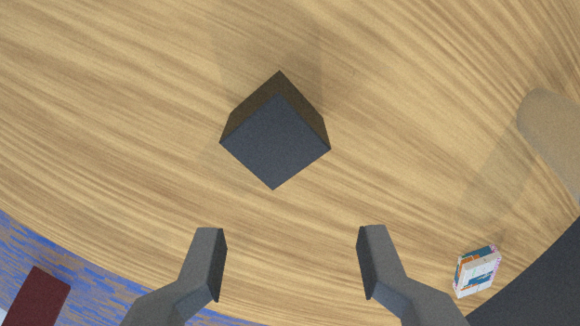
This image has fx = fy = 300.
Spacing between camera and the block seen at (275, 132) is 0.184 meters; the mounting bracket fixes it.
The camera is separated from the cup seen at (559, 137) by 0.171 meters.
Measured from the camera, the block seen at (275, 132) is 0.184 meters away.
